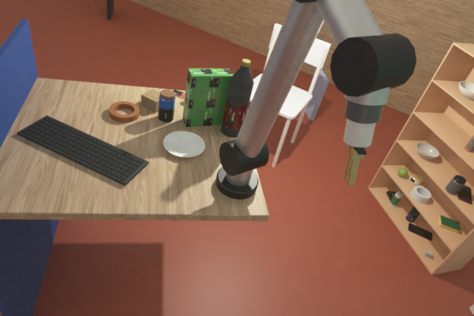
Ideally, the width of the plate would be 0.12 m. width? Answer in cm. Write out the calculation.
Distance ≈ 135.4 cm
Edges: (163, 141), (204, 146)
Size in pixels = sqrt((204 - 163)^2 + (146 - 141)^2) = 41 px
Focal length ≈ 370 px
Real size = distance * size in pixels / focal length = 135.4 * 41 / 370 = 15.0 cm
